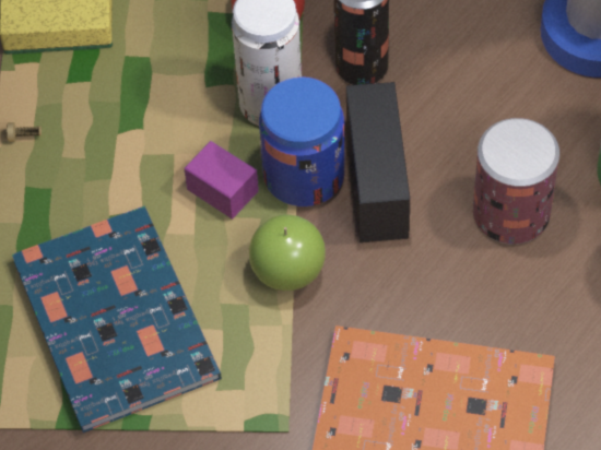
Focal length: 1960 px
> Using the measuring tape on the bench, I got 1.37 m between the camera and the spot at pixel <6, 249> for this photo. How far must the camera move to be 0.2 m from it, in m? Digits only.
1.17
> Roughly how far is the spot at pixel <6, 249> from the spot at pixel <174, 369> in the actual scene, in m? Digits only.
0.16
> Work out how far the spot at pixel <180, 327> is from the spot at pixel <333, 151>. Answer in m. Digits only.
0.16
